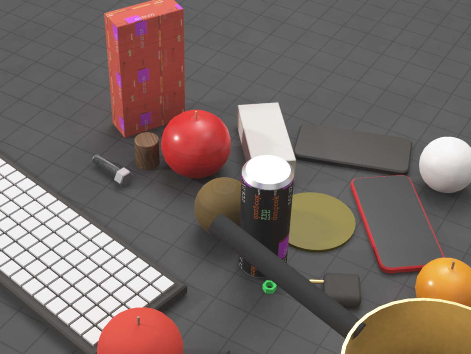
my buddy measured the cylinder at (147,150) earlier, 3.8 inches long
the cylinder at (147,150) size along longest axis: 3.8 inches
